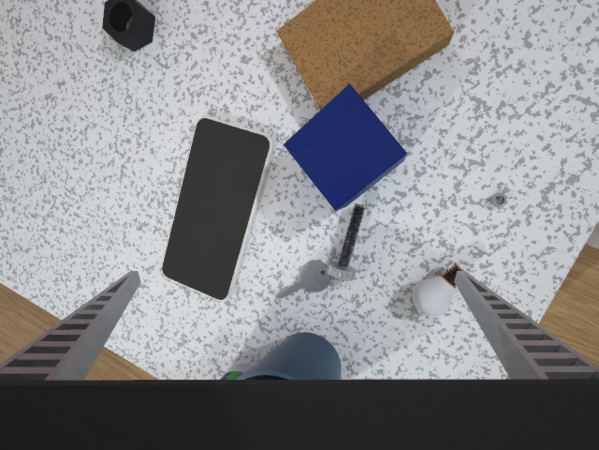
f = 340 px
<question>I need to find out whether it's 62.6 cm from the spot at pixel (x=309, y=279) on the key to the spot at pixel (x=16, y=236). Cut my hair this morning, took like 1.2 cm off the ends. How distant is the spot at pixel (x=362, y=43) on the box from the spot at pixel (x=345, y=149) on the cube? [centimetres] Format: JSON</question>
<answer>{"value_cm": 8.9}</answer>
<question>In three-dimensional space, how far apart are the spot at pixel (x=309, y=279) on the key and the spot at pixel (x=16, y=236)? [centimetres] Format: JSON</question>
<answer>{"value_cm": 35}</answer>
